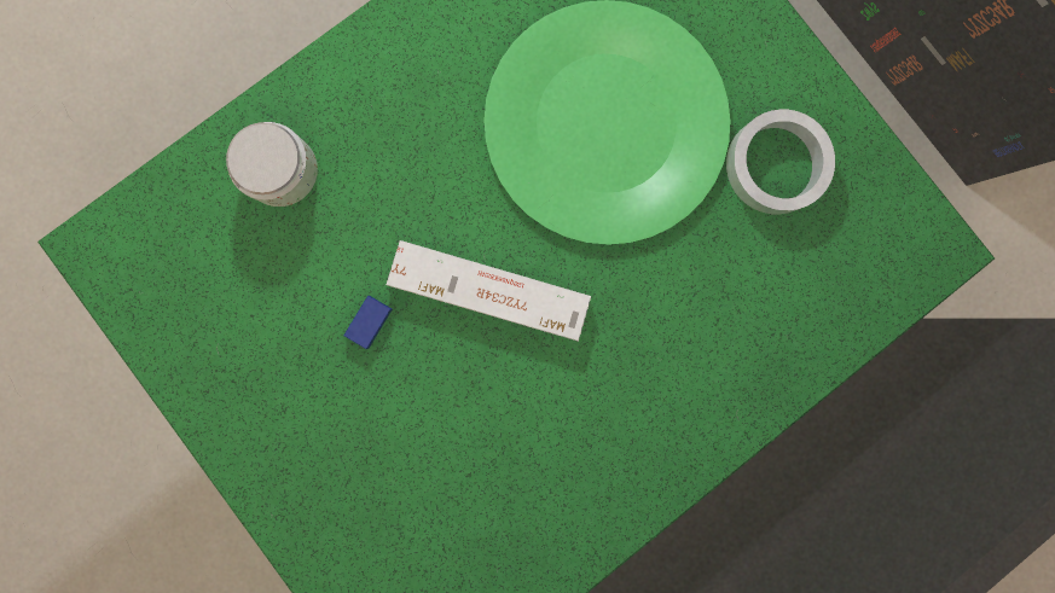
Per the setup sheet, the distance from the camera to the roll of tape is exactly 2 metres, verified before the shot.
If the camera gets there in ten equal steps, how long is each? It works out to 0.2 metres.
